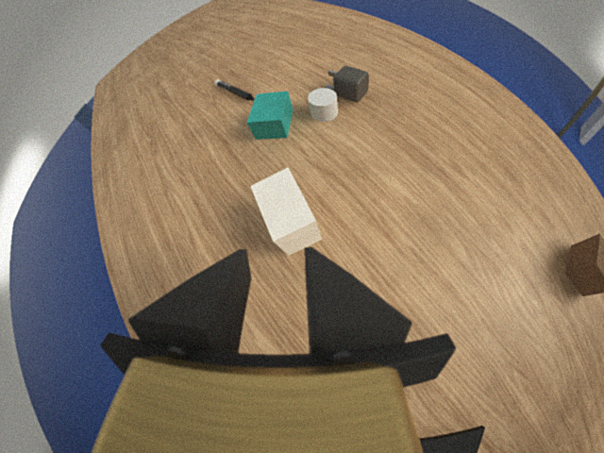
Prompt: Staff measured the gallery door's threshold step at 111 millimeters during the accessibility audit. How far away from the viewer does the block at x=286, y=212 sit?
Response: 182 millimeters.

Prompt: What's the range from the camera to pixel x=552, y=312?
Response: 148 millimeters.

